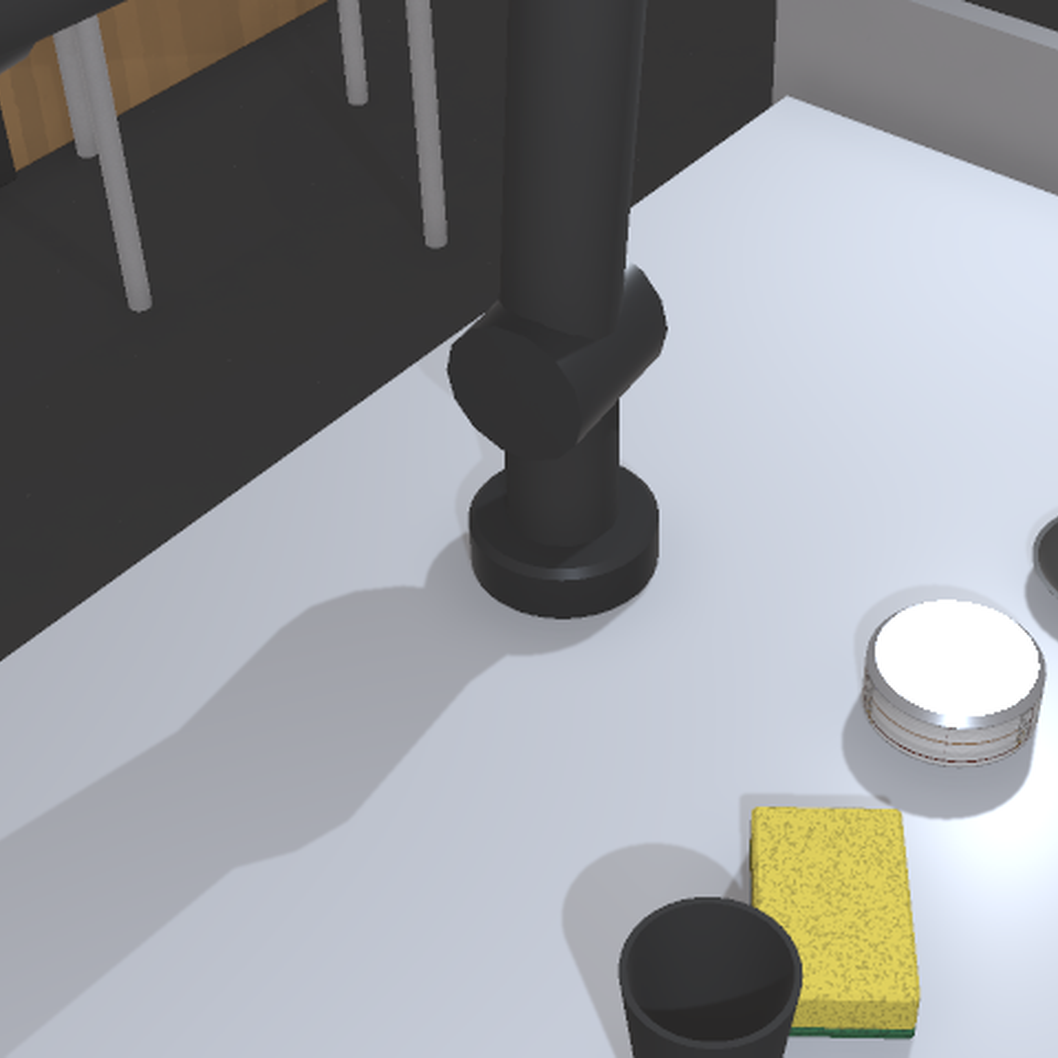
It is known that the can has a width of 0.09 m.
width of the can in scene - 0.09 m
